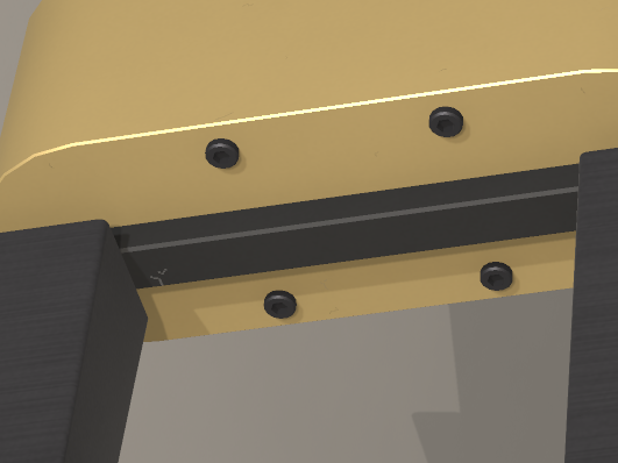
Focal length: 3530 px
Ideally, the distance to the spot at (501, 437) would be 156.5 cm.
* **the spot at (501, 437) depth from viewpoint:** 108.1 cm
